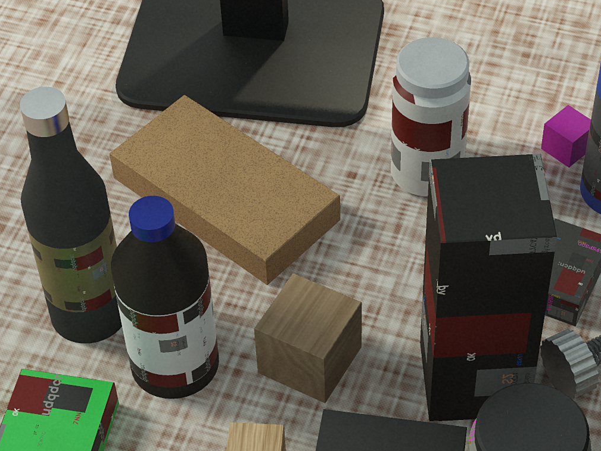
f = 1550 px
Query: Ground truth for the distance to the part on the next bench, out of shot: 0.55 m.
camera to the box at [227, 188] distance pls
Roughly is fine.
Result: Depth: 1.24 m.
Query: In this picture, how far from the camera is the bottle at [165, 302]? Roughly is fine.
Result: I'd estimate 1.06 m.
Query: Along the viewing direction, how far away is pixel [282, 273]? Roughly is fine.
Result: Approximately 1.22 m.
